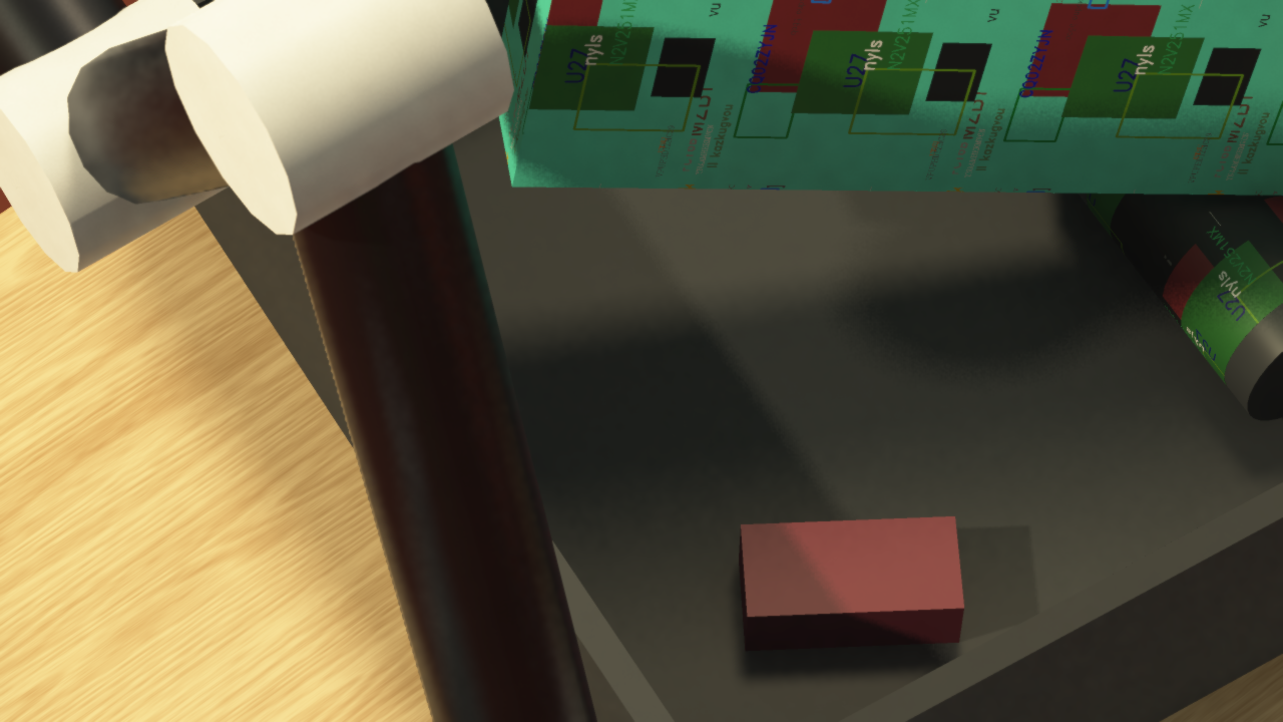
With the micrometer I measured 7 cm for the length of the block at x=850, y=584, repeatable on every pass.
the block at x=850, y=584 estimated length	7 cm.
